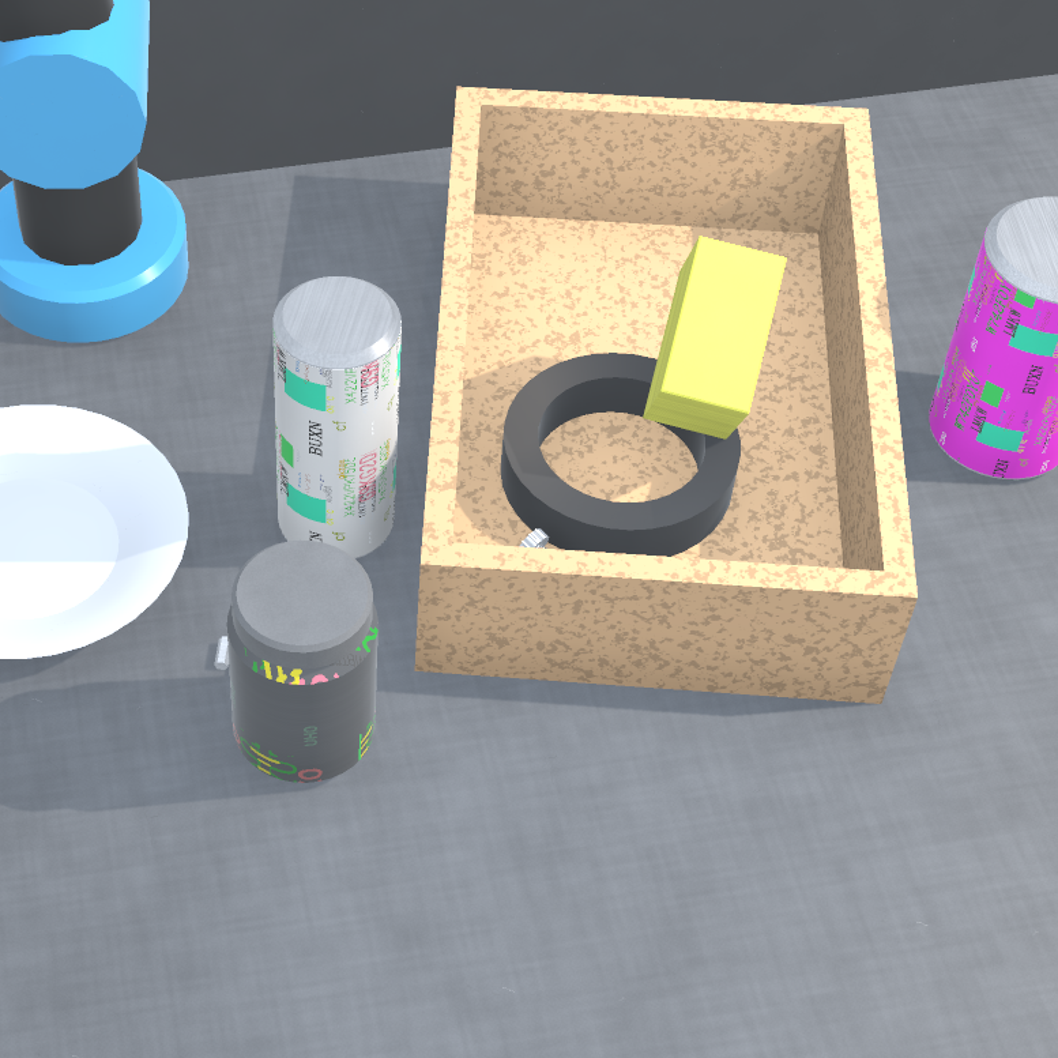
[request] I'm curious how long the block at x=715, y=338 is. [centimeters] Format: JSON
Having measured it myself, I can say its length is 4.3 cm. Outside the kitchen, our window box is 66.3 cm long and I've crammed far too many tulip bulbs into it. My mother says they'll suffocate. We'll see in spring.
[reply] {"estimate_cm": 4.3}
